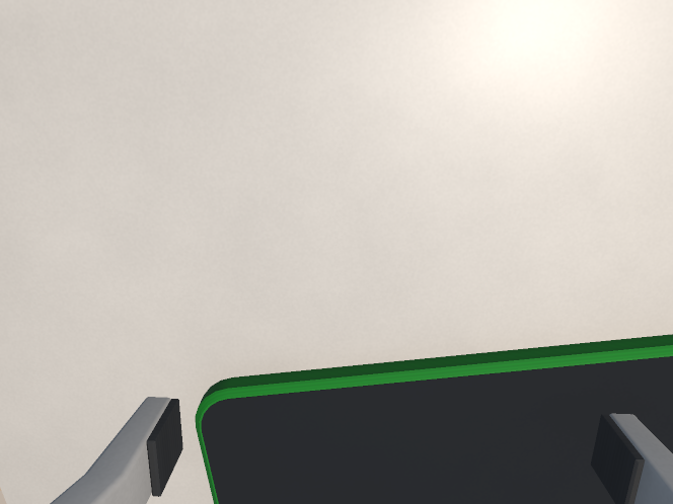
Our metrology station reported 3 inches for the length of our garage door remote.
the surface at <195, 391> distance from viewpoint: 5.3 inches
